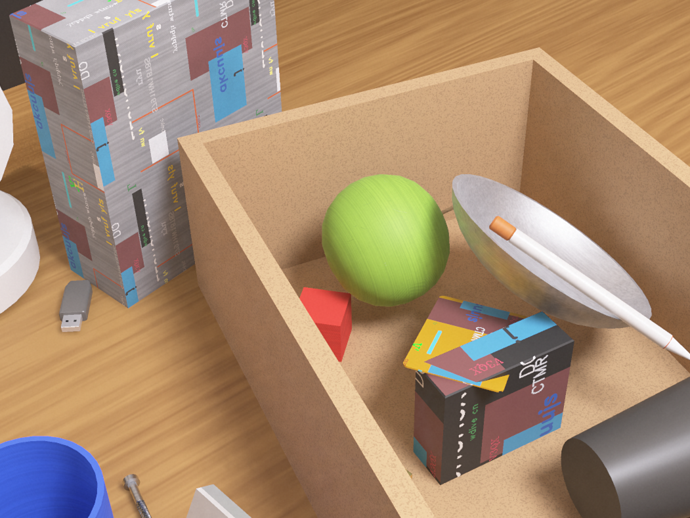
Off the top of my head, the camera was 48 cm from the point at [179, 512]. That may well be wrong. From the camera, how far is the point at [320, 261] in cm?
73.9
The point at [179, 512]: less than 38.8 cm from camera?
no
